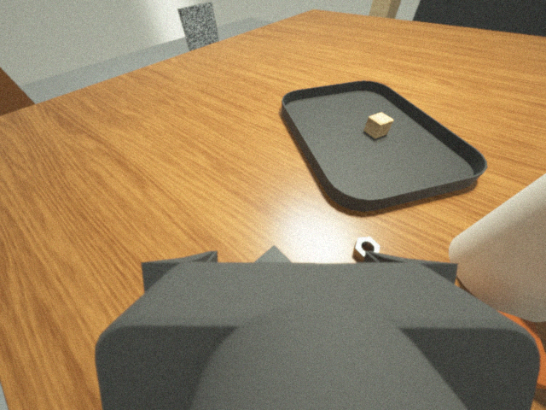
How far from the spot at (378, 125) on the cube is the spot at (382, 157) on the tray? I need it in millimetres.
~48 mm
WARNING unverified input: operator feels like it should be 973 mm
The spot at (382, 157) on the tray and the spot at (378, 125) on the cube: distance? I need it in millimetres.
Looks like 48 mm.
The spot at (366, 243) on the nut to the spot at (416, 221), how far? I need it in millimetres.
I get 67 mm.
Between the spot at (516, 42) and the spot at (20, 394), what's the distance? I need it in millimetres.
It comes to 1067 mm.
